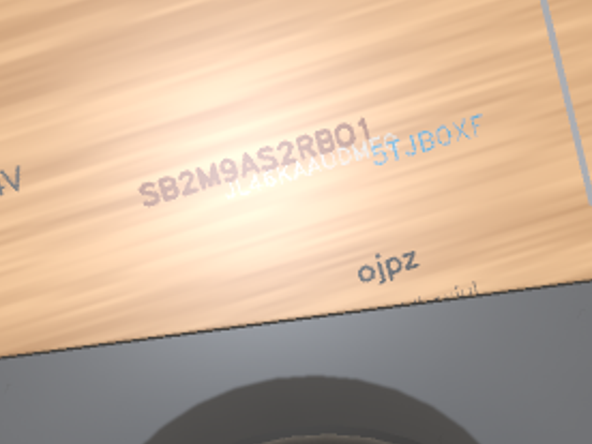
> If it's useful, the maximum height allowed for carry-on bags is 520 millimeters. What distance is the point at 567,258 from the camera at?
Around 379 millimeters.
